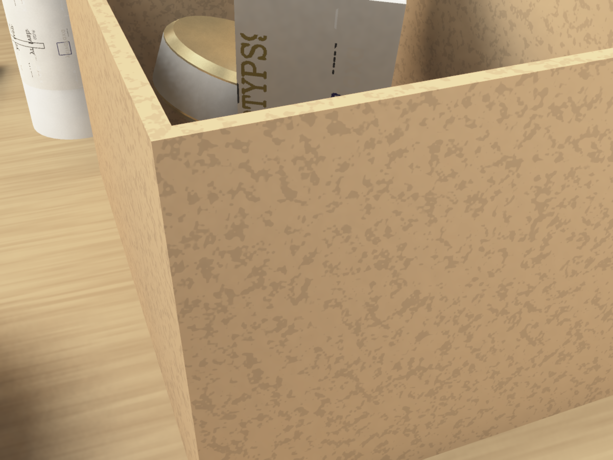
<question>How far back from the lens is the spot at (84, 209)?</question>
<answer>48.2cm</answer>
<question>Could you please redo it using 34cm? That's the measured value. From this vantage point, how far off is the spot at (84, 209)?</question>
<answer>34cm</answer>
